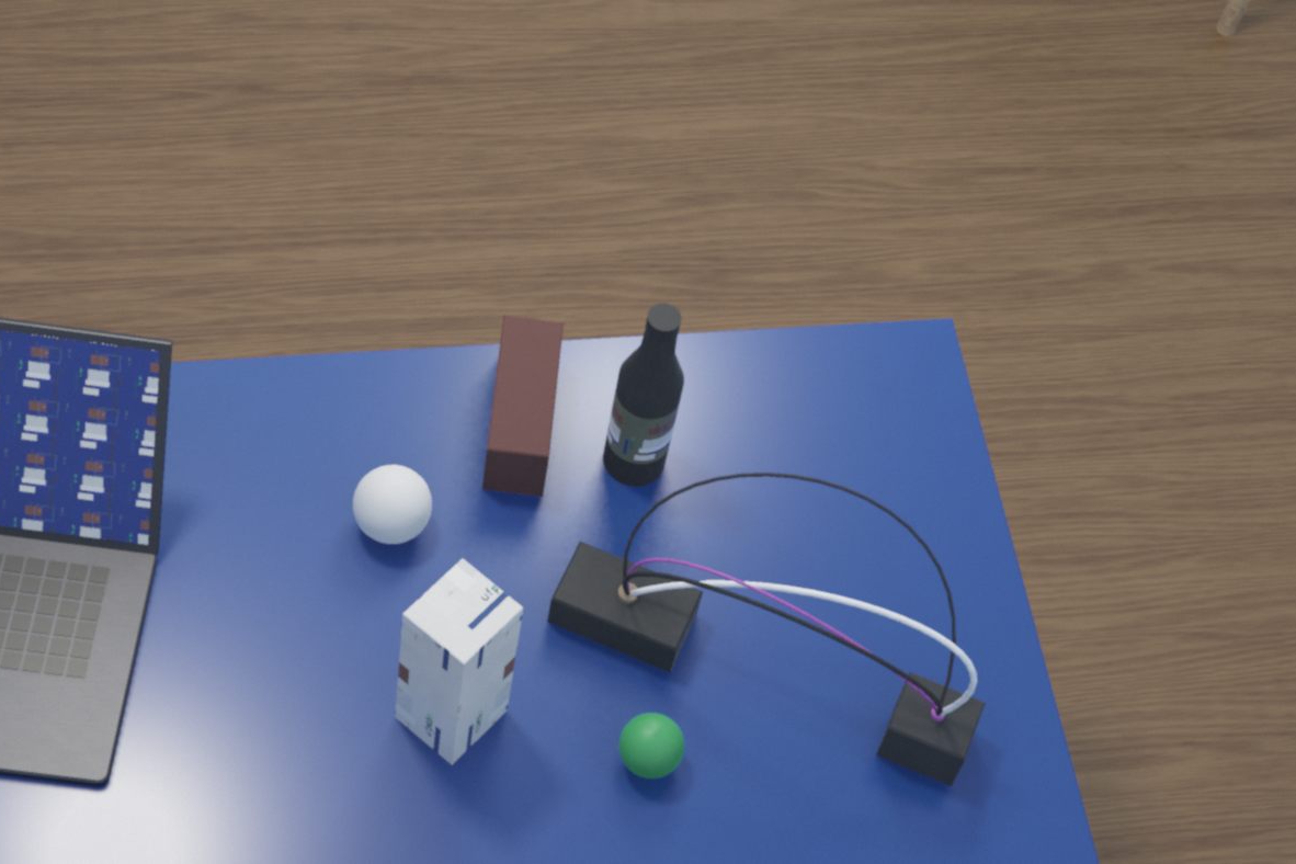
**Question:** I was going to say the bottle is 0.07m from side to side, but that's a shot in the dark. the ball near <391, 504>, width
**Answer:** 0.07m

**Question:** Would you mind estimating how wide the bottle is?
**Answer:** 0.06m

